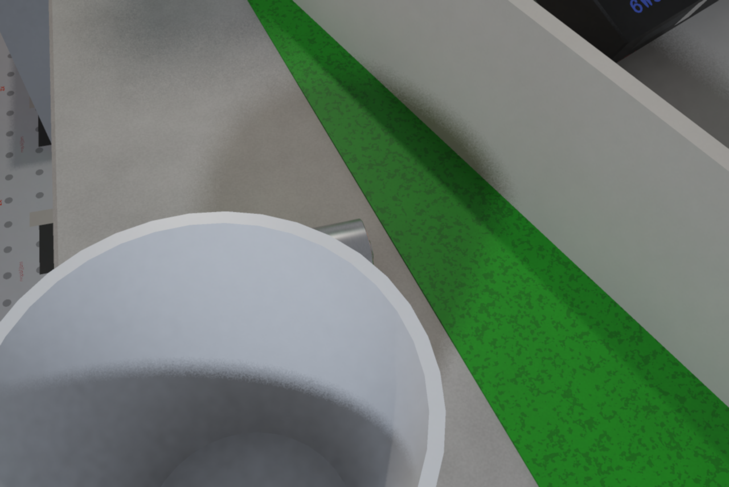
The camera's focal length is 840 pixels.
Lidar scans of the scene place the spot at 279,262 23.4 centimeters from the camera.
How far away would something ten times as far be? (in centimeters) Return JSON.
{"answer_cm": 234}

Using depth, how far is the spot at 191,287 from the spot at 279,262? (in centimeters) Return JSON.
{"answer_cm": 2.9}

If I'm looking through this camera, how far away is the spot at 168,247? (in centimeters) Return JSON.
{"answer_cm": 23}

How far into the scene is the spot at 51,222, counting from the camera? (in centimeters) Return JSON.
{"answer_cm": 185.2}

